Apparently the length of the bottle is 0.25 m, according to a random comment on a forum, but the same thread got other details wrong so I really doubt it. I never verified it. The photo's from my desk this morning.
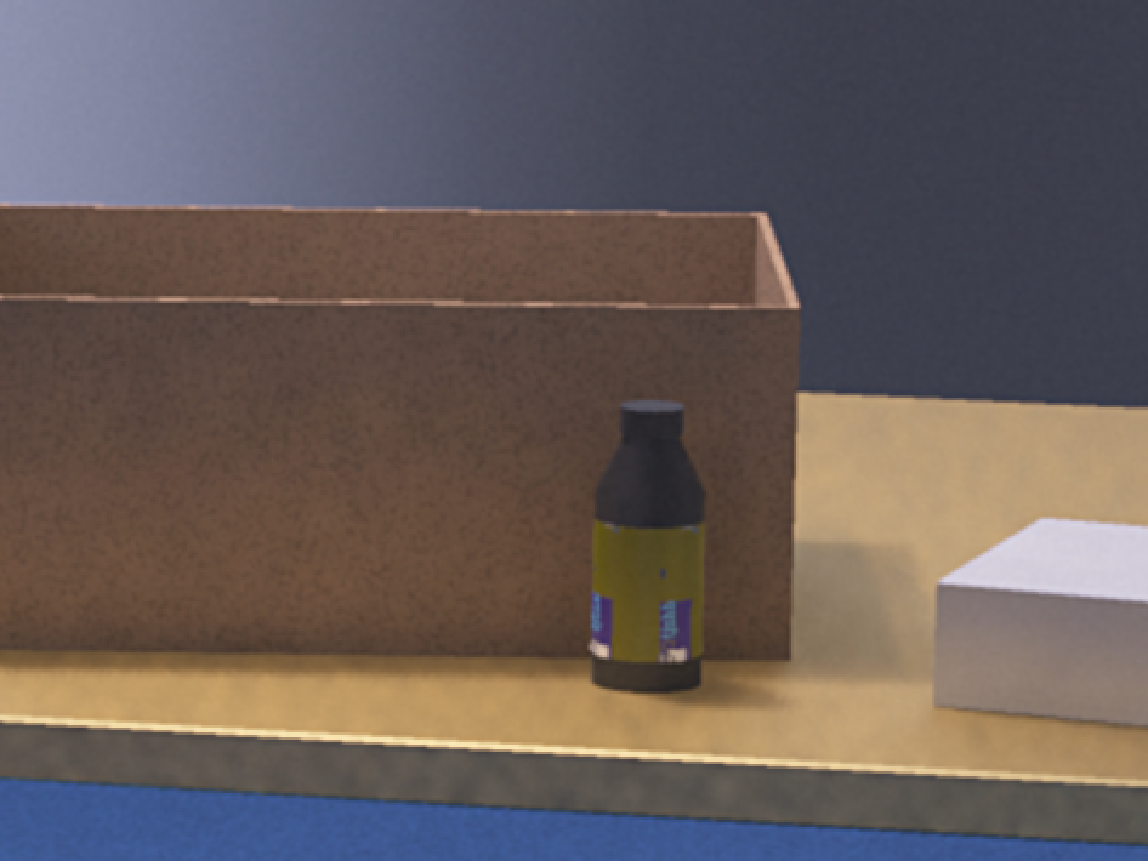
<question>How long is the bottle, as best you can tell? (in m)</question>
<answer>0.14 m</answer>
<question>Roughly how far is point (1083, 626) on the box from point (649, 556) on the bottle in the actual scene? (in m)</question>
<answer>0.2 m</answer>
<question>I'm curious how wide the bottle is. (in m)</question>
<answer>0.05 m</answer>
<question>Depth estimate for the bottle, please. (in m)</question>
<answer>3.33 m</answer>
